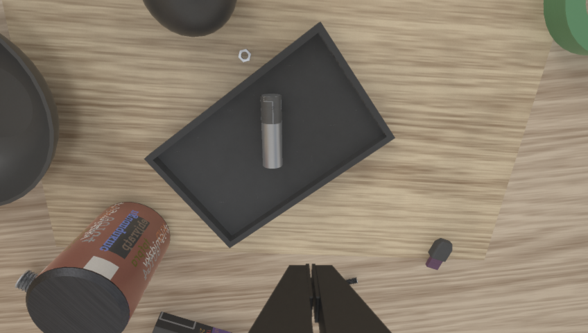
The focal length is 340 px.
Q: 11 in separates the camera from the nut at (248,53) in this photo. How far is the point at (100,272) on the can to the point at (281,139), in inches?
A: 6.7 in
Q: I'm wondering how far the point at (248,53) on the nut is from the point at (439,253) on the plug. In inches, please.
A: 10.6 in
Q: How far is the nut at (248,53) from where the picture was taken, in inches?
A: 11 in
